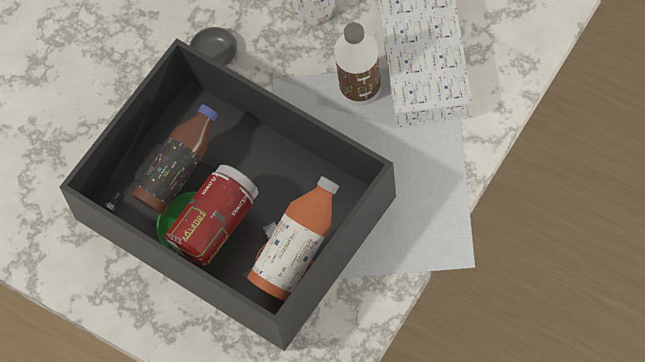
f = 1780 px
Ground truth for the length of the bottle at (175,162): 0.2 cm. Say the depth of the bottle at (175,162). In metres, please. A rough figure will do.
2.7 m.

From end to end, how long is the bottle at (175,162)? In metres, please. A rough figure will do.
I think there's been a mix-up: it looks like 0.2 m, not 0.2 cm.

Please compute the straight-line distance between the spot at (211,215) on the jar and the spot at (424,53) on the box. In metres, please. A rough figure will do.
0.4 m.

